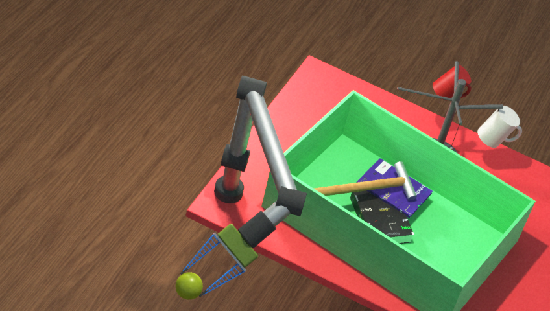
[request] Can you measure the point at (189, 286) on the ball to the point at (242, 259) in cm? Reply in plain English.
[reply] Between the point at (189, 286) on the ball and the point at (242, 259), the distance is 15 cm.
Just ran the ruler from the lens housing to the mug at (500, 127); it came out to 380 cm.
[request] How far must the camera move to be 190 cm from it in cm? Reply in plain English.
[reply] It works out to 190 cm.
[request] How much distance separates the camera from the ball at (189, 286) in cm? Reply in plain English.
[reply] The distance between the lens and the ball at (189, 286) is 326 cm.
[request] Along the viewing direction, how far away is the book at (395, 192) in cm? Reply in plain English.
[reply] The range from the camera to the book at (395, 192) is 375 cm.
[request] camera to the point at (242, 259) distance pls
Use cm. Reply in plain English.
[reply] The camera sees the point at (242, 259) at a depth of 329 cm.
